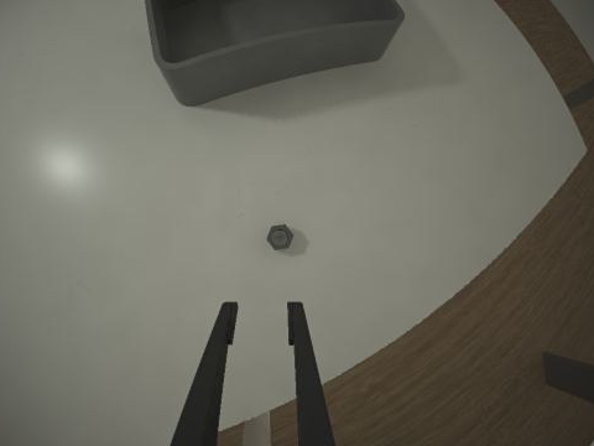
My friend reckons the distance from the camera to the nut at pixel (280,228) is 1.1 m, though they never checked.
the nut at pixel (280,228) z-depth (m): 0.23
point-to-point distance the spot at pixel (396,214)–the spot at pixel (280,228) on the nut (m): 0.11
